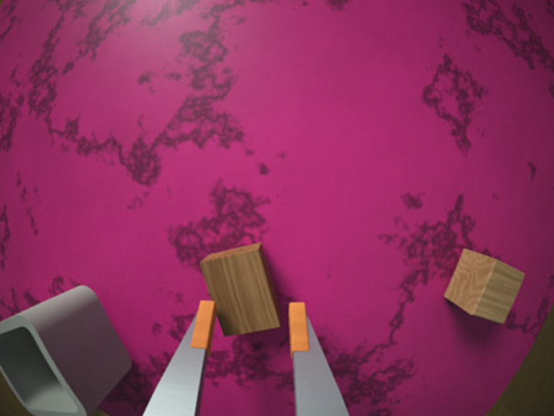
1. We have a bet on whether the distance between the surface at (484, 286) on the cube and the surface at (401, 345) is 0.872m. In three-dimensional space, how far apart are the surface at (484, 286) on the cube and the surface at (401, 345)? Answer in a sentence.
I'd say 0.071m.
